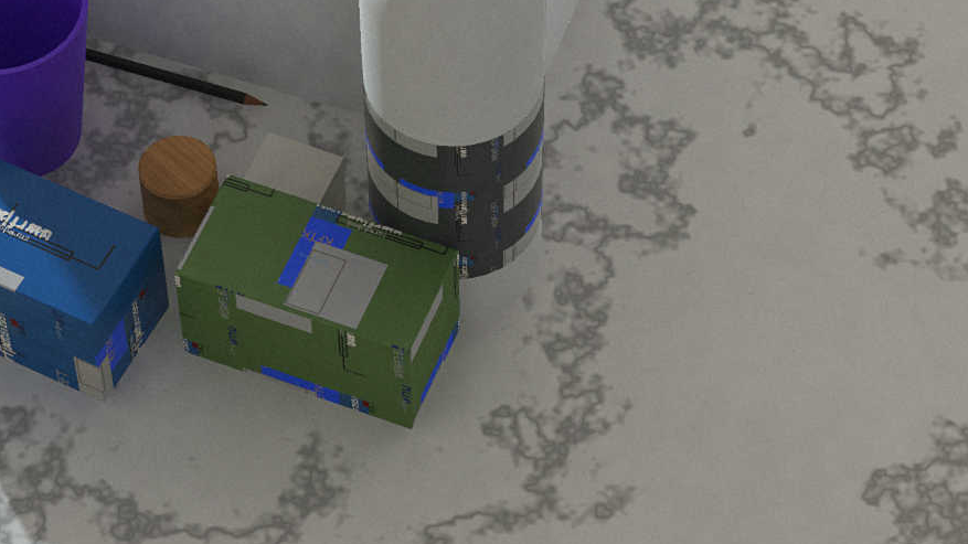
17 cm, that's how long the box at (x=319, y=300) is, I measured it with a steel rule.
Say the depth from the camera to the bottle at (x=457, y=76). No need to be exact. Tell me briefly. That's 199 cm.
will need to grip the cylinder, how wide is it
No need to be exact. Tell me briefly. 5 cm wide.
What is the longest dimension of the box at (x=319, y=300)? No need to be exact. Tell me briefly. It's 17 cm, as stated.
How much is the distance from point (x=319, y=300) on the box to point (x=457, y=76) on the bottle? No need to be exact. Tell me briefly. Straight line: 19 cm.
